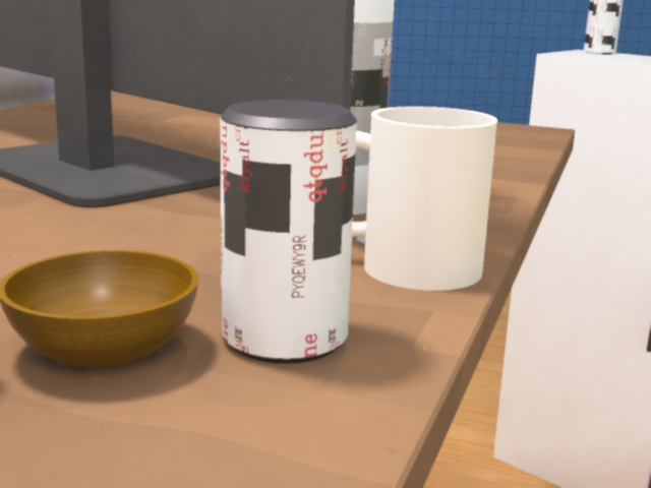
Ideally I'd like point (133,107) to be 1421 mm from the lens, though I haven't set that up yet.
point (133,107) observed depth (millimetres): 1148
